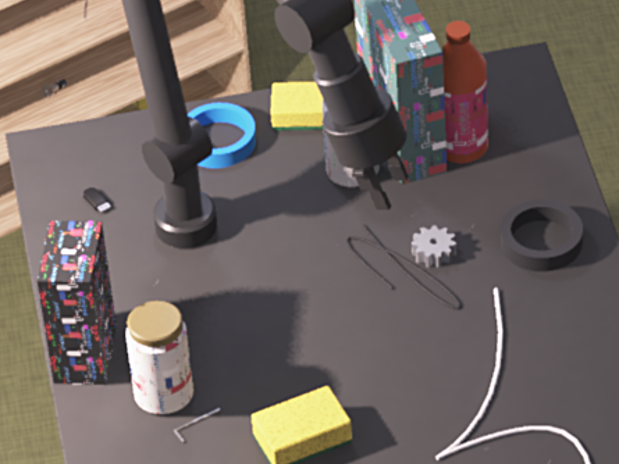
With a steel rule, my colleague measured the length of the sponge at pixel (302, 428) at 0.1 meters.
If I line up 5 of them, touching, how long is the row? 0.5 meters
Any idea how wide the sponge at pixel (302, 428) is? 0.07 meters
